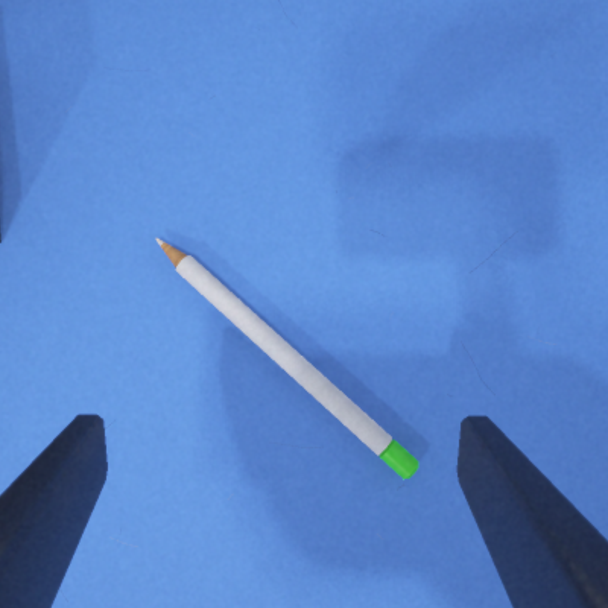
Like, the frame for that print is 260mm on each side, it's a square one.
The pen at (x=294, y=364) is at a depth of 209mm.
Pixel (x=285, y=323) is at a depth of 219mm.
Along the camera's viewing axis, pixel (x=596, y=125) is 230mm out.
